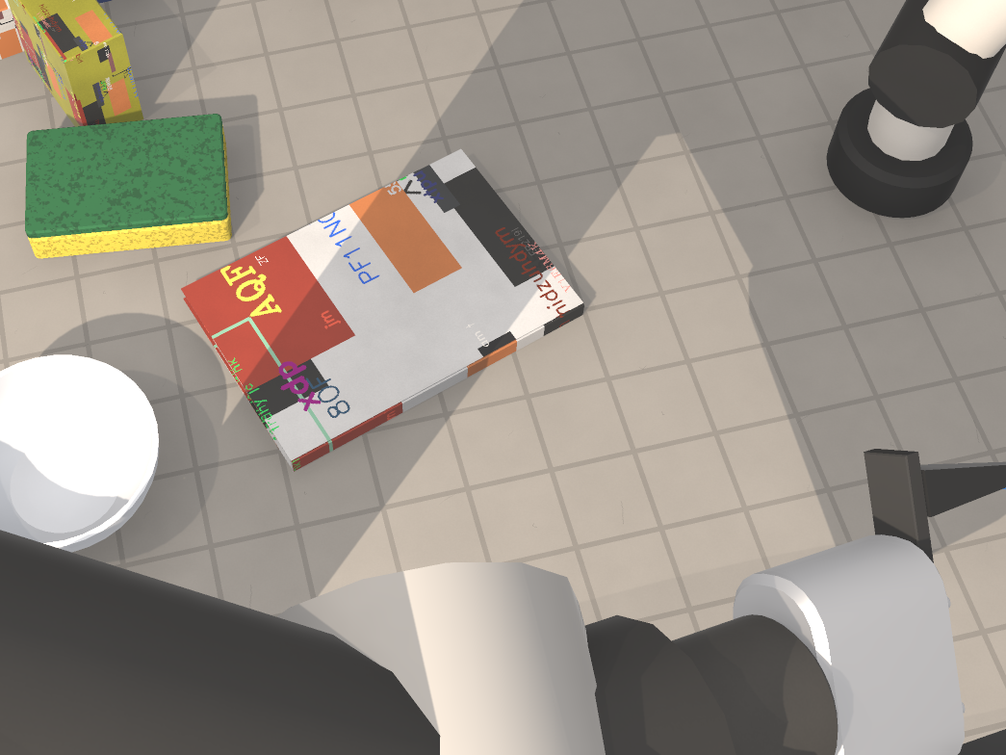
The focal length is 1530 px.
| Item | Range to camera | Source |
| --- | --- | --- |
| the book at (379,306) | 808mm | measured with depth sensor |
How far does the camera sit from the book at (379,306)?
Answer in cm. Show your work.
Distance ≈ 80.8 cm (as stated)
So the depth is 80.8 cm.
